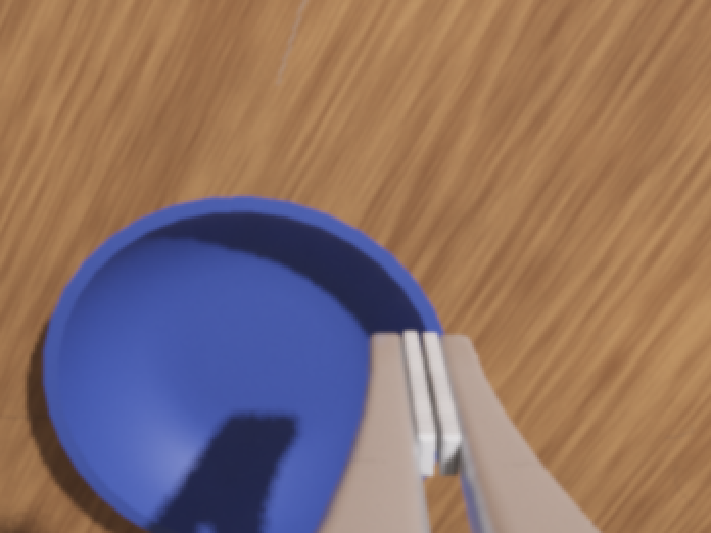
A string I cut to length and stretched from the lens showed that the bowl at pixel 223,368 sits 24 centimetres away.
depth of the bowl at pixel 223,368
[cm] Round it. 24 centimetres.
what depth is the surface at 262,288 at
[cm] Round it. Approx. 23 centimetres.
